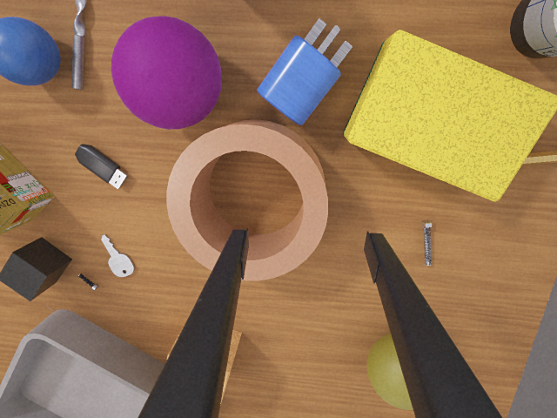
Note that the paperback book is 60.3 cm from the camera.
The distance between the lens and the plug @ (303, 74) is 21 cm.
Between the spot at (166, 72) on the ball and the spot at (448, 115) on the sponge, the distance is 16.6 cm.
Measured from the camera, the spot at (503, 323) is 28.9 cm away.
